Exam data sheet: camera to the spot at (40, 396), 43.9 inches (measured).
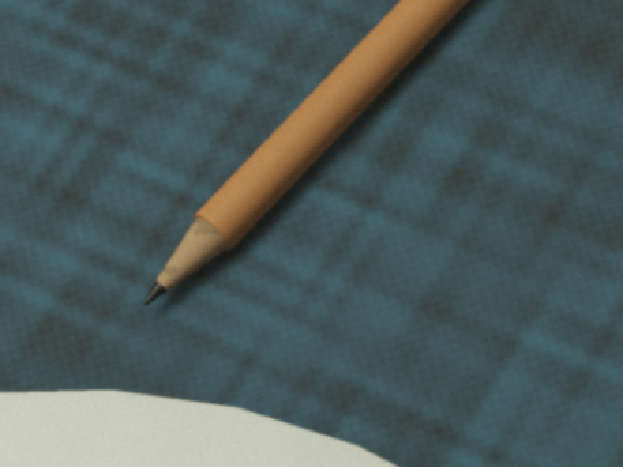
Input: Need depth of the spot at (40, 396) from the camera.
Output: 43.9 inches
